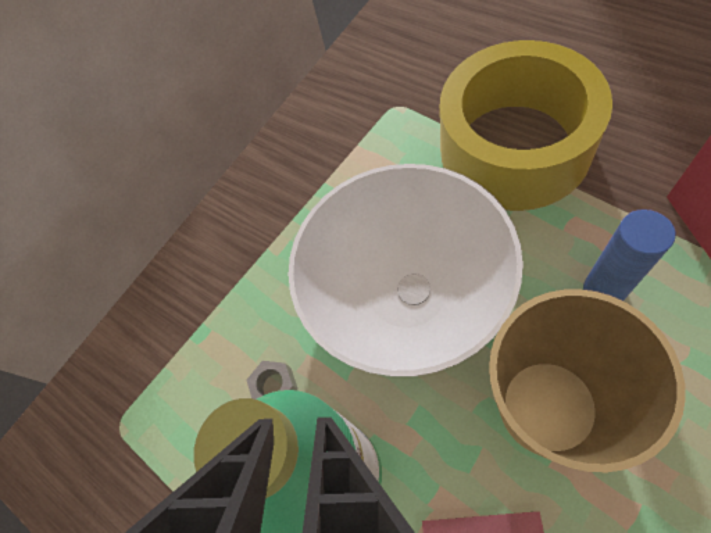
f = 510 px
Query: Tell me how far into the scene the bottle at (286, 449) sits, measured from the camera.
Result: 15.3 cm.
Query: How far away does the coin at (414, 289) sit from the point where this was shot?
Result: 32.3 cm.
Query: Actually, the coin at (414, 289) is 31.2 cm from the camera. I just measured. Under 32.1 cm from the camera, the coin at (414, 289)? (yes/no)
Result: Yes.
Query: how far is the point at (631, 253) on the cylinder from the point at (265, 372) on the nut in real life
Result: 20.5 cm.
